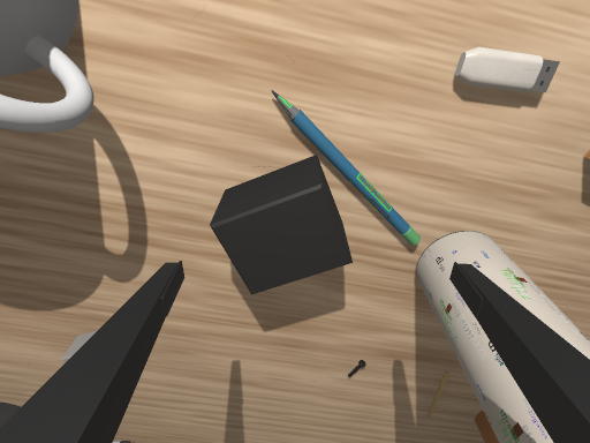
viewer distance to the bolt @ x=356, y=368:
27.1 centimetres
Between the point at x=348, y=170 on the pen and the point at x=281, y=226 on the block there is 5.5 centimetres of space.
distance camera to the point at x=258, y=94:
17.8 centimetres
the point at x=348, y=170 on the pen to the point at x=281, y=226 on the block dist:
5.5 centimetres
